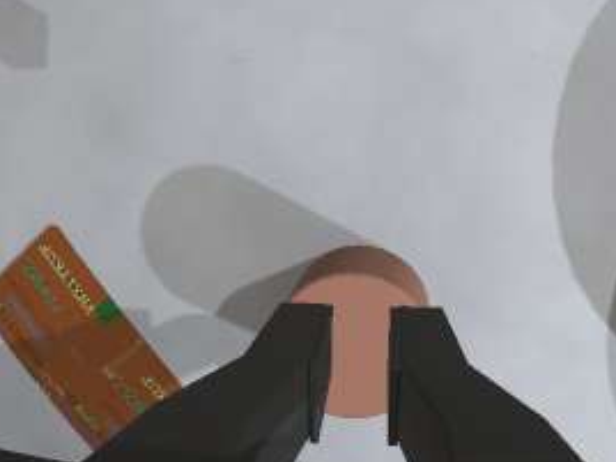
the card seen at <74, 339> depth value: 8.9 inches.
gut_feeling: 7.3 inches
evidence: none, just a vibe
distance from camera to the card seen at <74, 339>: 8.9 inches.
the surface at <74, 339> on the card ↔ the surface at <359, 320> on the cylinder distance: 4.5 inches.
